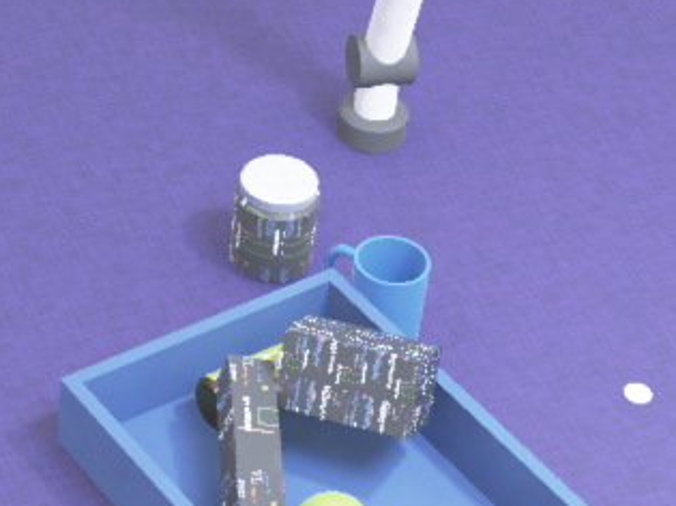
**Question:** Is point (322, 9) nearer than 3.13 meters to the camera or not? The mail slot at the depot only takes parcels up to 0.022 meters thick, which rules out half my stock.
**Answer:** yes

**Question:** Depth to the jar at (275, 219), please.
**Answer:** 2.22 meters

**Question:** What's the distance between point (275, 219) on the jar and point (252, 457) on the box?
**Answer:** 0.31 meters

